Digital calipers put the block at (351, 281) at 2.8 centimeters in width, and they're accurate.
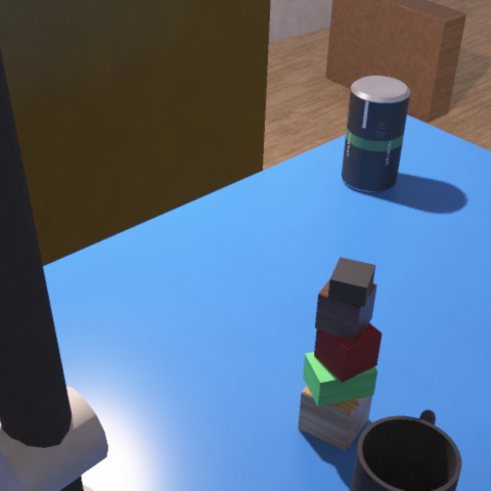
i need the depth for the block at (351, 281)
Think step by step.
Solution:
Real size: about 2.8 cm (as stated)
Edge pixels: (331, 277), (371, 286)
Apparent size = sqrt((371 - 331)^2 + (286 - 277)^2) = 41 px
Focal length: about 830 px
Depth = focal length * real size / apparent size = 830 * 2.8 / 41 = 56.7 cm
